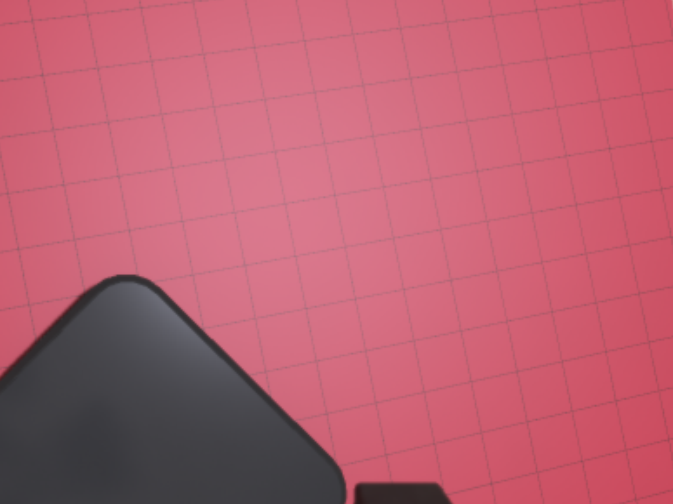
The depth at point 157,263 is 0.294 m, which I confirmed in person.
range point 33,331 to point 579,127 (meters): 0.187
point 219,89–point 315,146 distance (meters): 0.034
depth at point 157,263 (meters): 0.294
